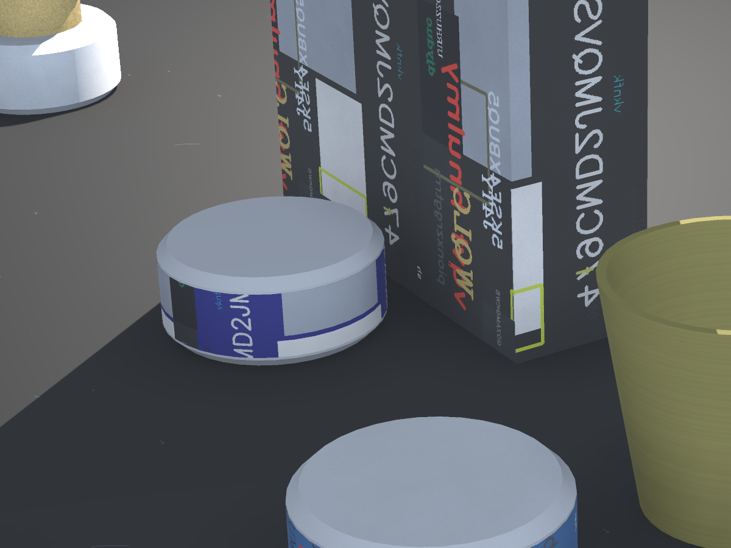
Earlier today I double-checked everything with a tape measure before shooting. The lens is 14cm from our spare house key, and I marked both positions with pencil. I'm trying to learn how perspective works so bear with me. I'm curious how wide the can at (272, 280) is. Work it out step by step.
Distance ≈ 79.6 cm
Edges: (160, 291), (385, 270)
Span in the image = √((385 - 160)² + (291 - 270)²) = 226 px
Focal length ≈ 2170 px
Actual span = distance × span in the image / focal length = 79.6 × 226 / 2170 = 8.3 cm
